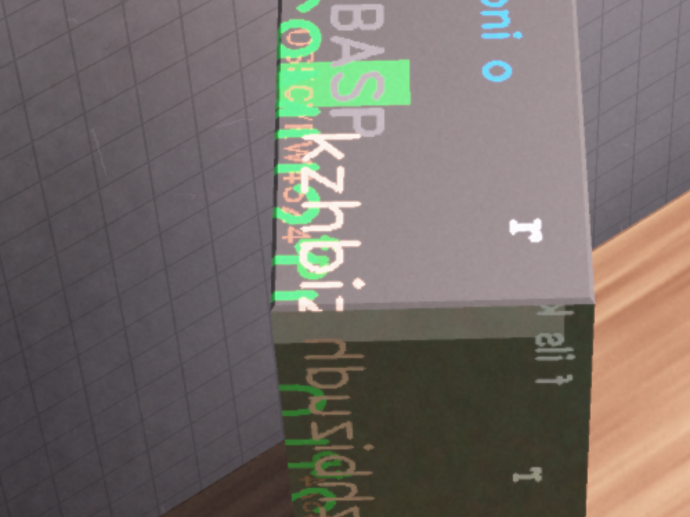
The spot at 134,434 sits 35.4 inches from the camera.
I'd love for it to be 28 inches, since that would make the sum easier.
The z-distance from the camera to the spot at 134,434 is 35.4 inches.
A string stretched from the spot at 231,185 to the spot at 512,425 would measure 14.1 inches.
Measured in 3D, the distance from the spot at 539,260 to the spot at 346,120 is 1.8 inches.
